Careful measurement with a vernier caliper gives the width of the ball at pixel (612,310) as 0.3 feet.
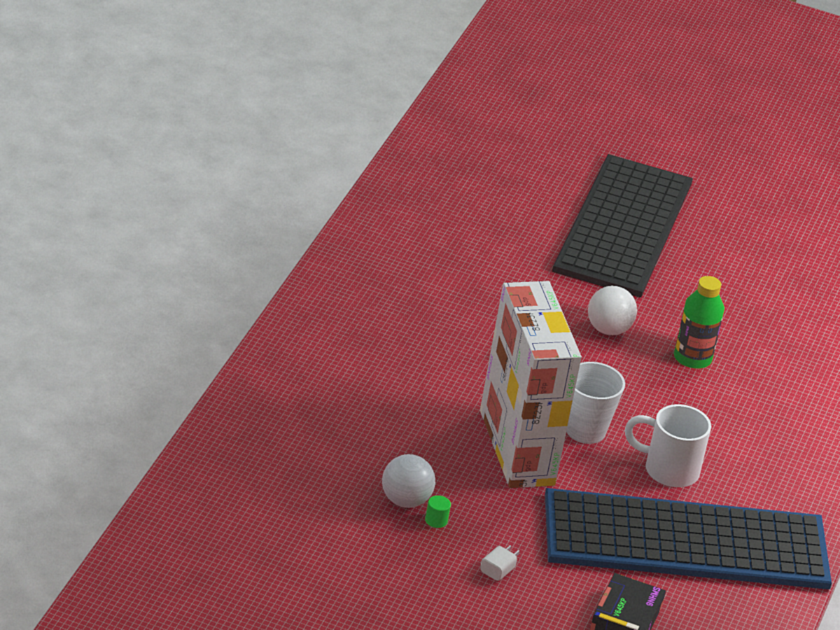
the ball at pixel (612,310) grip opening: 0.3 feet.
